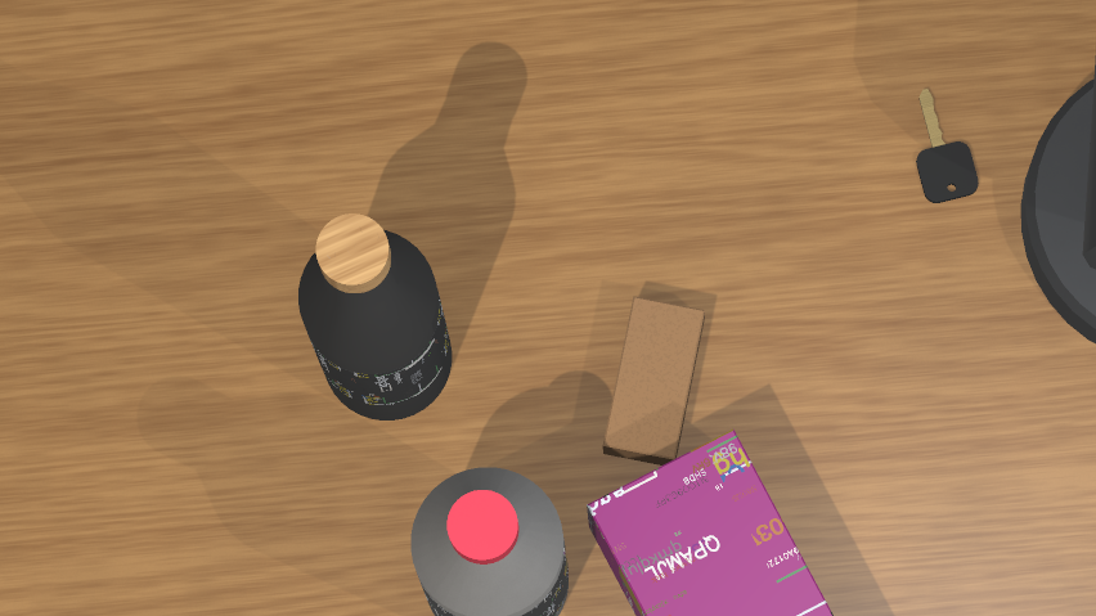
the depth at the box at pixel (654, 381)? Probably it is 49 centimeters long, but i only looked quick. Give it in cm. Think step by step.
Real size ≈ 7.3 cm
Edges: (638, 459), (669, 304)
Size in pixels = √((669 - 638)² + (459 - 304)²) = 158 px
Focal length ≈ 4300 px
Distance = focal length × real size / size in pixels = 4300 × 7.3 / 158 = 198.7 cm
